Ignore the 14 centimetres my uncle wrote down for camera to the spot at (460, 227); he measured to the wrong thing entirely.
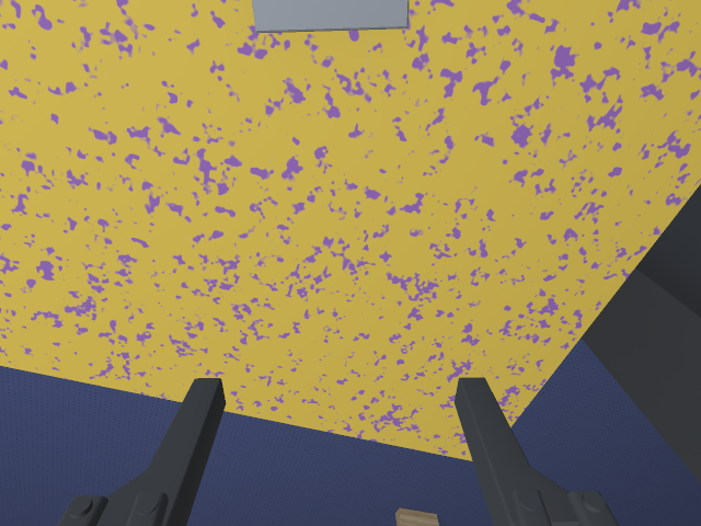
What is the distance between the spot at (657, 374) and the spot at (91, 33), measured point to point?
65 centimetres
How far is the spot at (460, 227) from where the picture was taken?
24 centimetres
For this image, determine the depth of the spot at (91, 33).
18 centimetres
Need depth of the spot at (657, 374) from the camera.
52 centimetres
